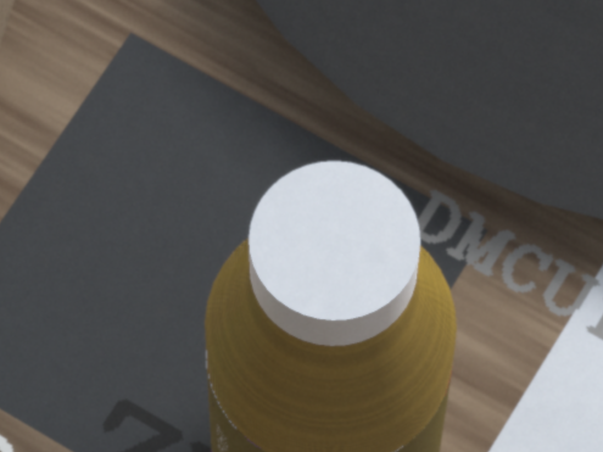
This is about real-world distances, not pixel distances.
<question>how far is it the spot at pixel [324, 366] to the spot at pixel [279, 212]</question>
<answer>approximately 31 mm</answer>
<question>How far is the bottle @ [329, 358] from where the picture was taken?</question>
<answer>approximately 581 mm</answer>
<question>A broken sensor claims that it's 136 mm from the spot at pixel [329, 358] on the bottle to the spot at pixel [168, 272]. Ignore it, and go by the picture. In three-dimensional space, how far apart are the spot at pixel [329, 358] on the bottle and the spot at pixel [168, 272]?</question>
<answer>approximately 141 mm</answer>
